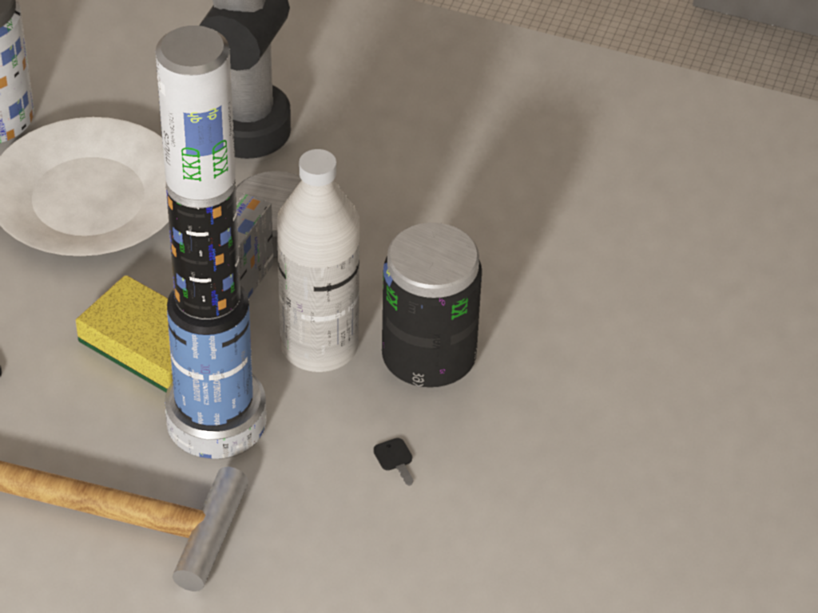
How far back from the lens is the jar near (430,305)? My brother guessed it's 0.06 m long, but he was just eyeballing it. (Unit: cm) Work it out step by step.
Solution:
True size ≈ 14.6 cm
Edge pixels: (426, 386), (435, 222)
Apparent size = √((435 - 426)² + (386 - 222)²) = 164 px
Focal length ≈ 2290 px
Distance from the camera = focal length · true size / apparent size = 2290 · 14.6 / 164 = 203.9 cm
